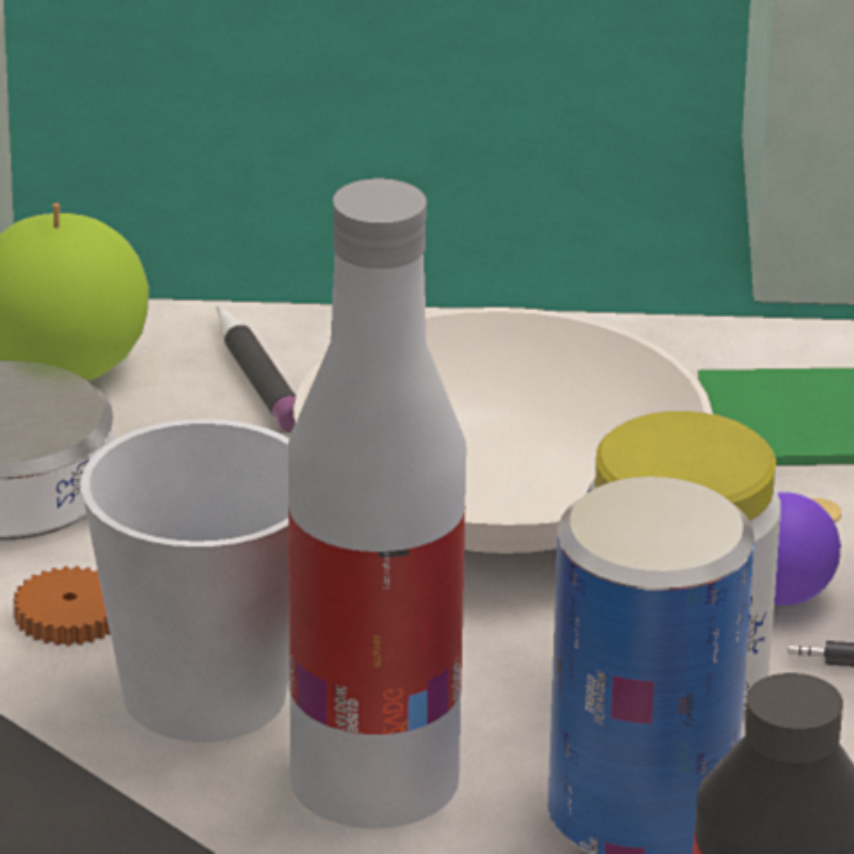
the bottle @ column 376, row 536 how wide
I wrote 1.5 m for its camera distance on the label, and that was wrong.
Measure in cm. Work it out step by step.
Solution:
Depth: about 133.7 cm
Edge pixels: (289, 504), (465, 504)
Span in the image = 465 - 289 = 176 px
Focal length: about 3990 px
Real span = depth * span in the image / focal length = 133.7 * 176 / 3990 = 5.9 cm
